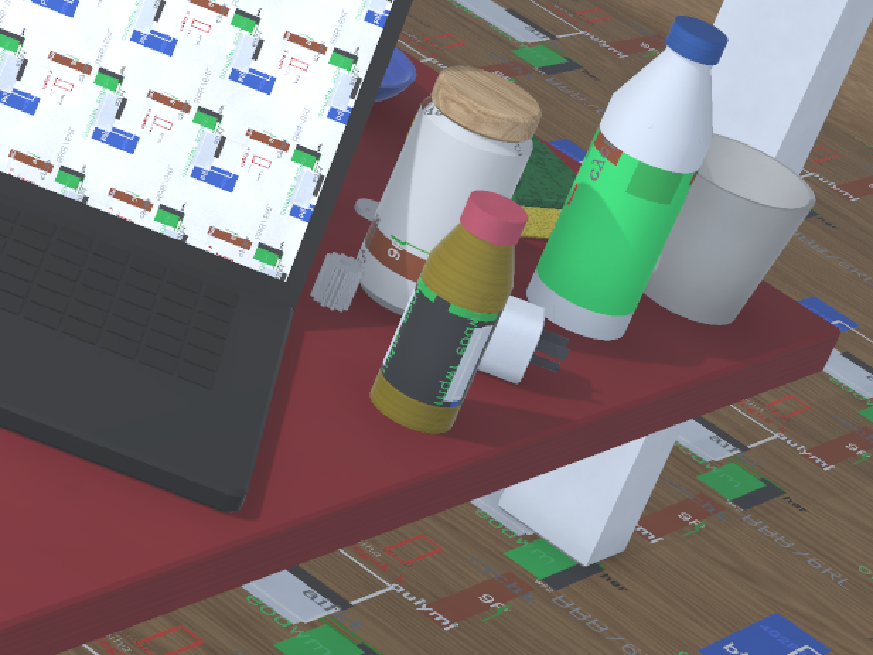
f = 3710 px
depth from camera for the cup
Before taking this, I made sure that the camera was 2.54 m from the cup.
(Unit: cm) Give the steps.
Depth = 254.0 cm (as stated)
So the depth is 254.0 cm.
